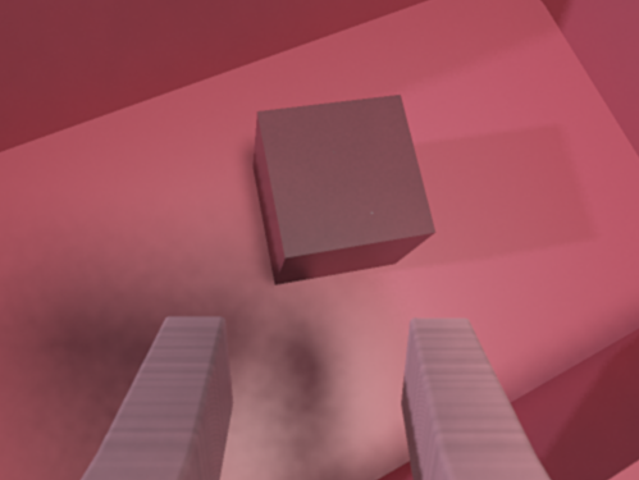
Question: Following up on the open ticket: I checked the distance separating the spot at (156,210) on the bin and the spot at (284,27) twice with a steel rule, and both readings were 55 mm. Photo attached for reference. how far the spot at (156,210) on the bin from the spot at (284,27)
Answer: 55 mm

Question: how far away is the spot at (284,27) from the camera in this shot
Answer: roughly 142 mm

